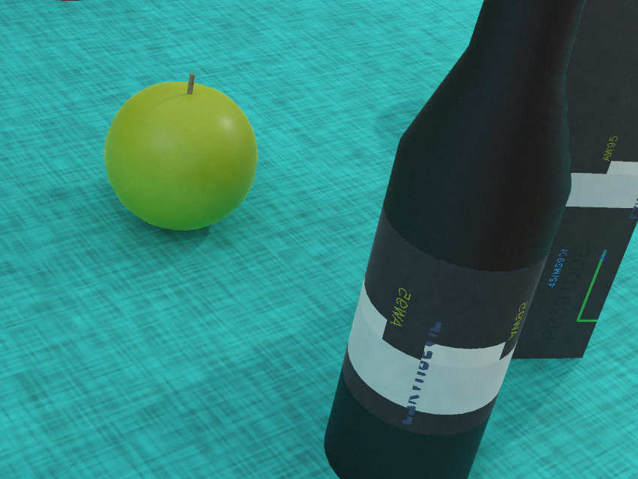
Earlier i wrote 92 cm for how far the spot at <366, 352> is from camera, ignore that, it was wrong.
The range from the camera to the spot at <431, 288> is 38.7 cm.
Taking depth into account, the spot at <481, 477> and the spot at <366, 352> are 8.7 cm apart.
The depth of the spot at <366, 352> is 41.8 cm.
